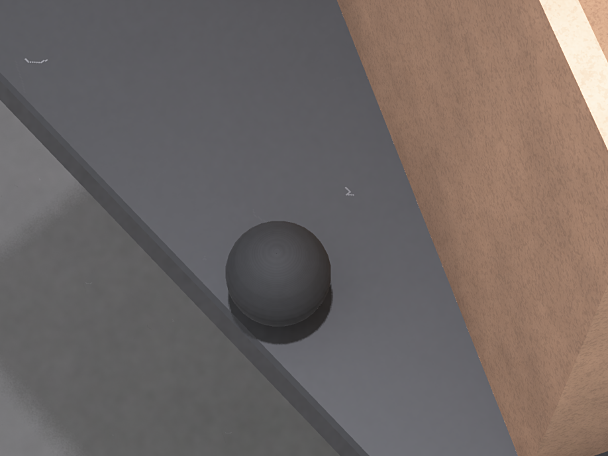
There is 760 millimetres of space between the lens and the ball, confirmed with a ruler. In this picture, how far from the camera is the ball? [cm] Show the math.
Depth ≈ 76.0 cm (given)
Answer: 76.0 cm
